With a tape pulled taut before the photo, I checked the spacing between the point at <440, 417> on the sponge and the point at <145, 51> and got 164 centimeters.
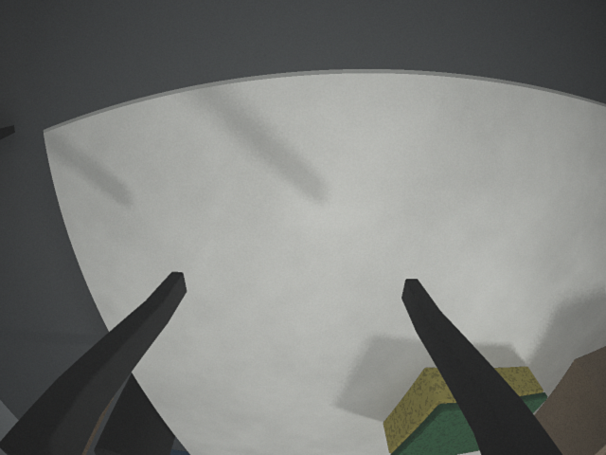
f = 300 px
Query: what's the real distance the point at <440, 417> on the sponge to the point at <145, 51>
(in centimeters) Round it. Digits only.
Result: 164
